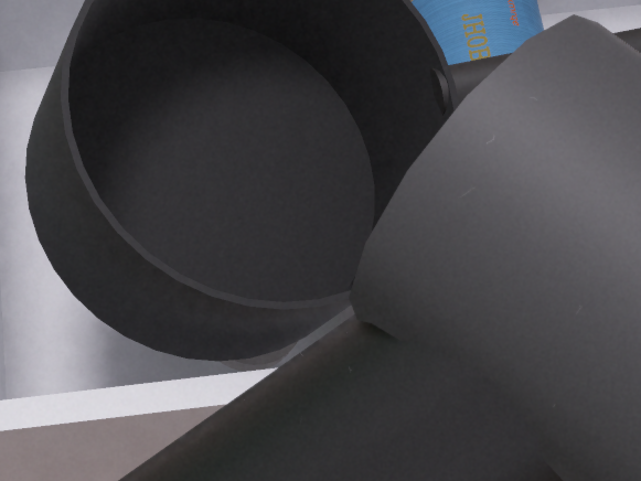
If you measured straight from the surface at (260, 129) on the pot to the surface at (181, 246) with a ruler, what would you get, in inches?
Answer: Somewhere around 2.8in.
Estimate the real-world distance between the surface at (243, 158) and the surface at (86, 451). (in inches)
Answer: My estimate is 6.2in.
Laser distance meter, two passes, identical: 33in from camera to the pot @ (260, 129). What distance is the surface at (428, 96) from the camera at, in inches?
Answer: 31in from the camera.
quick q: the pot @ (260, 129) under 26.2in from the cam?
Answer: No.
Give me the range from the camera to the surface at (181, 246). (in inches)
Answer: Depth: 31.8in.
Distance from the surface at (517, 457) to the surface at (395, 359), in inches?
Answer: It comes to 1.1in.
